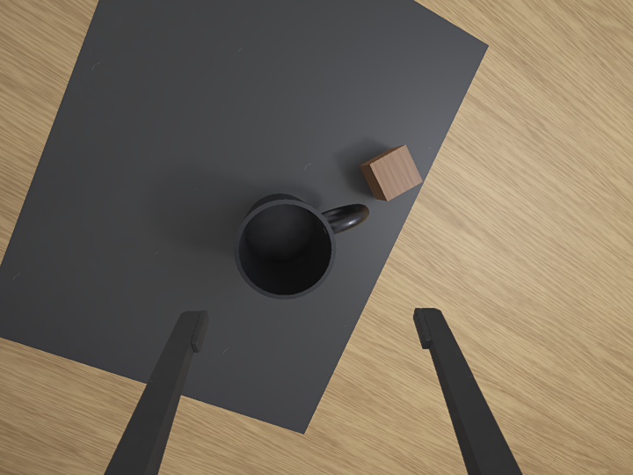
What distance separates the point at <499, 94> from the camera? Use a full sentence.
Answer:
The distance from the camera to the point at <499, 94> is 34.1cm.
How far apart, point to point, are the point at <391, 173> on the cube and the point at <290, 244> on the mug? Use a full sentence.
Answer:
The distance from the point at <391, 173> on the cube to the point at <290, 244> on the mug is 10.9cm.
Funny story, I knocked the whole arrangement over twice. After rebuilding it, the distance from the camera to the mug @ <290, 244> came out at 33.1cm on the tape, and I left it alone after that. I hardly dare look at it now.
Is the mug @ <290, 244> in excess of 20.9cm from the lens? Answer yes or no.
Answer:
Yes.
